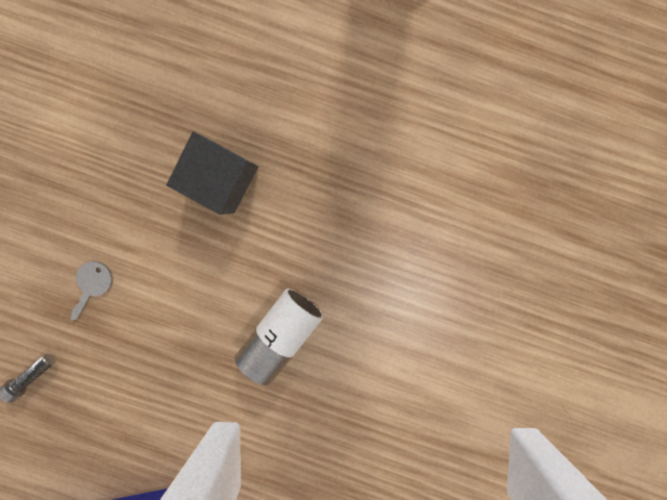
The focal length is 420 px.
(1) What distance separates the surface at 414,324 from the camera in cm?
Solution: 31.1 centimeters
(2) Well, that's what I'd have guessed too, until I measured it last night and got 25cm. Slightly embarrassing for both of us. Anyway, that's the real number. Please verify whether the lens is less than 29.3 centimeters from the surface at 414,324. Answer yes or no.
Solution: yes
